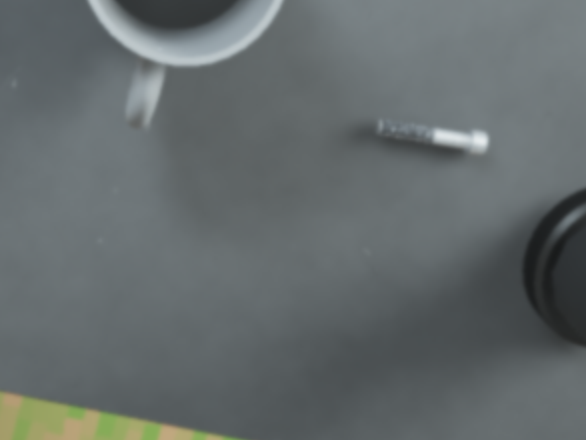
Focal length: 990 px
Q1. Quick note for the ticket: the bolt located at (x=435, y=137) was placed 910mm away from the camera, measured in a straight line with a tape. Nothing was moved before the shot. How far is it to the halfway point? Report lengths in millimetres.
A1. 455mm

